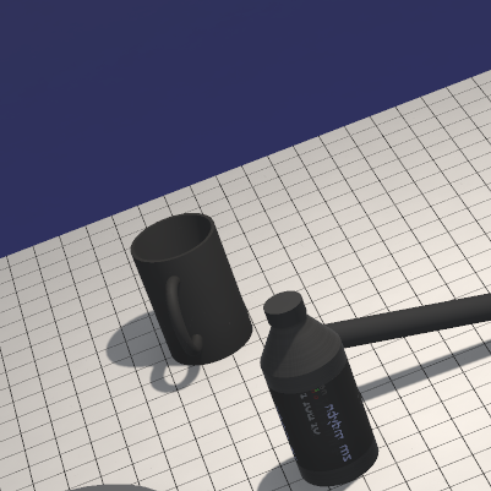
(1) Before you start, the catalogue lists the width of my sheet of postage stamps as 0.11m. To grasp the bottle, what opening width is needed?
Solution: That'd be about 0.06m.
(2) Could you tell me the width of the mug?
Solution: Just about 0.07m.
